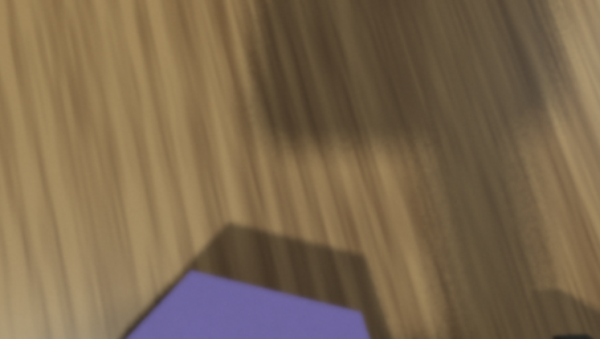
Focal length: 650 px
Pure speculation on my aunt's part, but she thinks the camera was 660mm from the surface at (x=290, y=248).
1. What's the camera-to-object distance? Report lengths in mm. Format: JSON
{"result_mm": 106}
